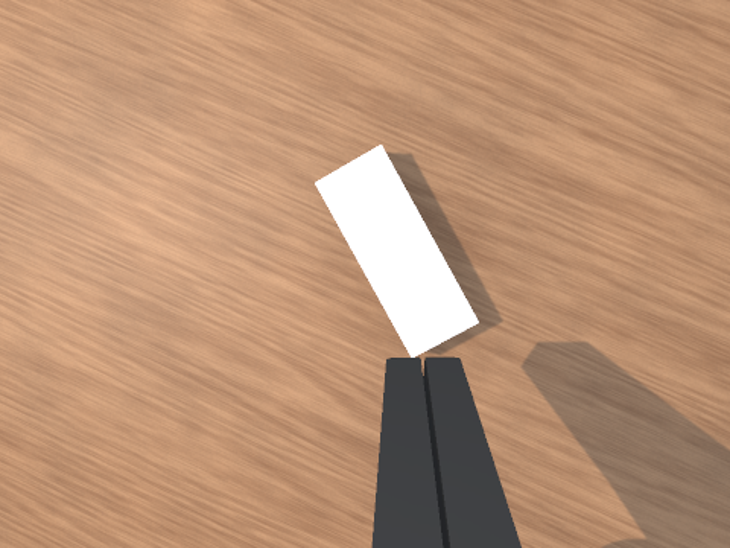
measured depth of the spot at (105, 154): 6.4 inches
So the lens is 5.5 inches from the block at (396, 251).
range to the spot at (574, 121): 5.6 inches
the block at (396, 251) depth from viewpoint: 5.5 inches
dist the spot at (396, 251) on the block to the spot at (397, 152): 1.3 inches
